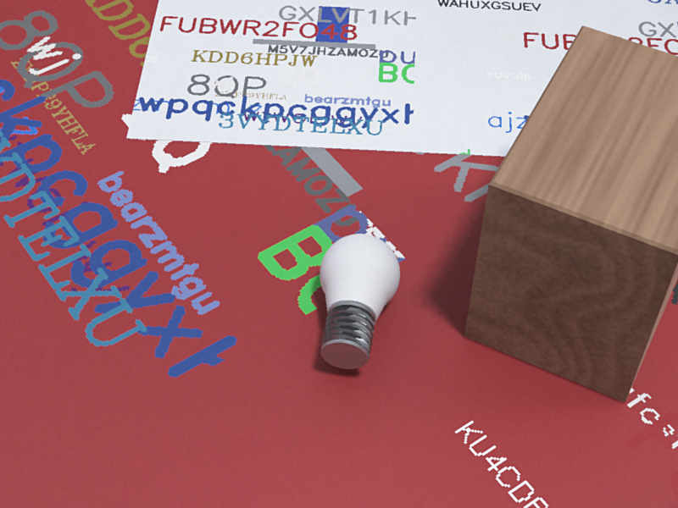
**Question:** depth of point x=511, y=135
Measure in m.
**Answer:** 0.394 m

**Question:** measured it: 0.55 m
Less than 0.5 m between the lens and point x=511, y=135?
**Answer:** No

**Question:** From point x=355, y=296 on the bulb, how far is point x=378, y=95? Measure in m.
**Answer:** 0.143 m

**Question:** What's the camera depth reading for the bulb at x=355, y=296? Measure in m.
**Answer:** 0.458 m

